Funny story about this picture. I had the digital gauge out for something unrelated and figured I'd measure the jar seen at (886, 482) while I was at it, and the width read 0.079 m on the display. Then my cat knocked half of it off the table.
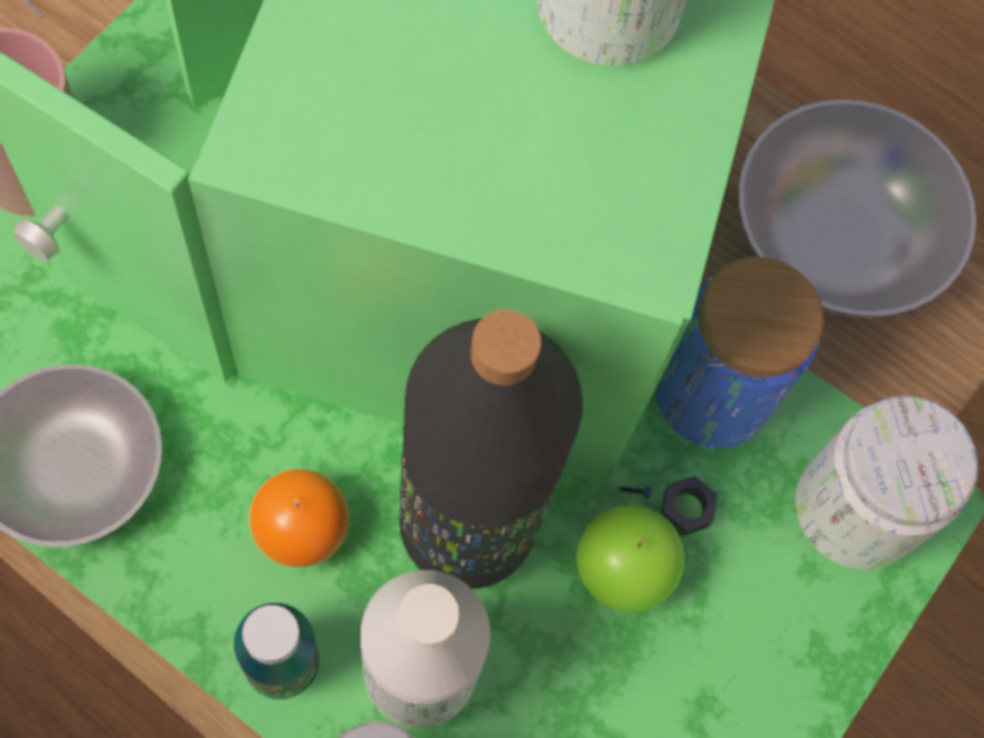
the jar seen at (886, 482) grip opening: 0.079 m
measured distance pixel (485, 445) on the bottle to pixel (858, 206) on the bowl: 0.459 m
